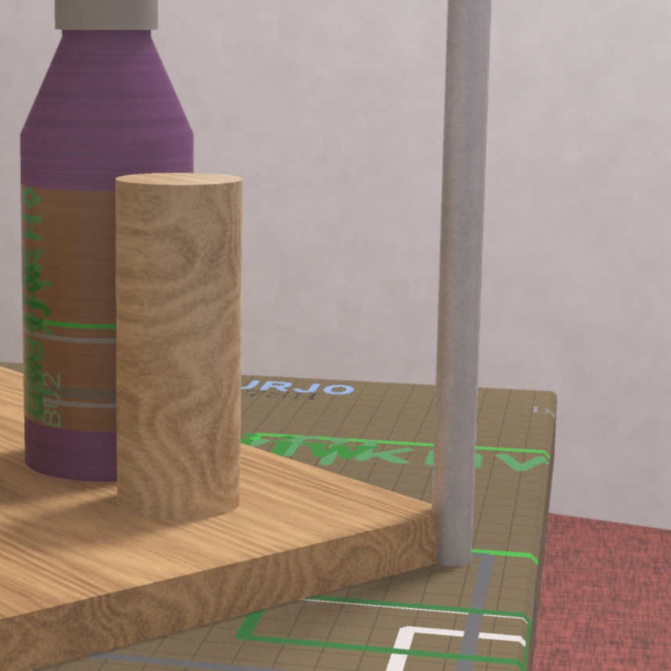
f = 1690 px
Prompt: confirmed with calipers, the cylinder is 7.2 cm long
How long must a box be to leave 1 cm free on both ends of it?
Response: 9.2 cm

